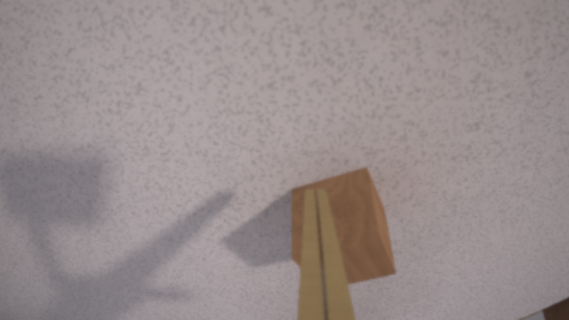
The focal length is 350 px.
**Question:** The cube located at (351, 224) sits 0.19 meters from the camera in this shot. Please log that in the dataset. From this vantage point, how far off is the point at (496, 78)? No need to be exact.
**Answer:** The z-distance from the camera to the point at (496, 78) is 0.16 meters.

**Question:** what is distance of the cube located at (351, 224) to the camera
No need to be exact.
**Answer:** The distance between the lens and the cube located at (351, 224) is 0.19 meters.

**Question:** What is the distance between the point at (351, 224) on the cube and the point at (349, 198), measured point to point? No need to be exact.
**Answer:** As the crow flies, the point at (351, 224) on the cube to the point at (349, 198) is 0.02 meters.

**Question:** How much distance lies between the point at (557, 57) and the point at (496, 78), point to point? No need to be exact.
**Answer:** The segment joining the point at (557, 57) and the point at (496, 78) has a length of 0.04 meters.

